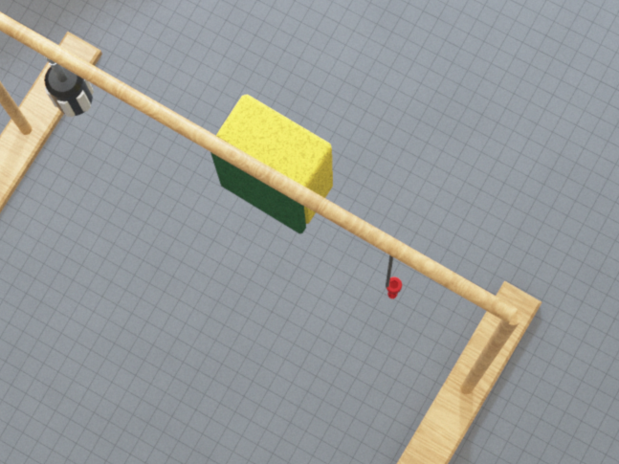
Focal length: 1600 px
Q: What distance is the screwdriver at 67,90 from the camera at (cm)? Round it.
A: 92 centimetres
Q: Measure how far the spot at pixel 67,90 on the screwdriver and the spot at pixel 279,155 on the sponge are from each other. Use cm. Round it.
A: 15 centimetres
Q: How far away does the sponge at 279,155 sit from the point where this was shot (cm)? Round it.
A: 85 centimetres
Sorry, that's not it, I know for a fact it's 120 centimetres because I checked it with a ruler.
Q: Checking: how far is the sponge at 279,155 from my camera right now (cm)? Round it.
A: 120 centimetres
